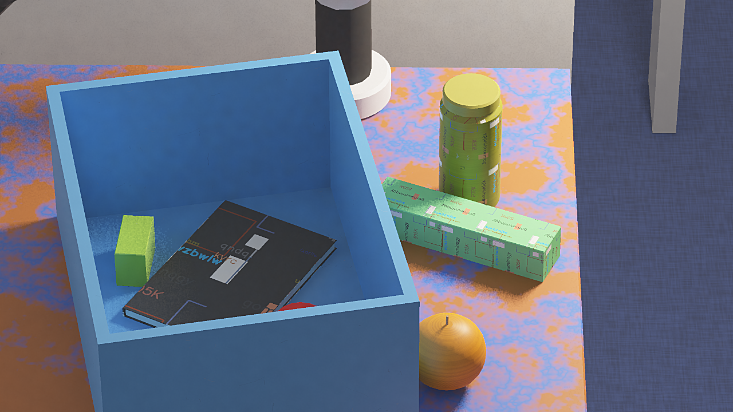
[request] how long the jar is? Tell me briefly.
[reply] Estimated 0.4 feet.
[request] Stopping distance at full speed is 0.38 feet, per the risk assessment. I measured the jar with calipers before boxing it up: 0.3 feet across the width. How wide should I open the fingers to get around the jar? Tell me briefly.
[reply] Using the given value, 0.3 feet.
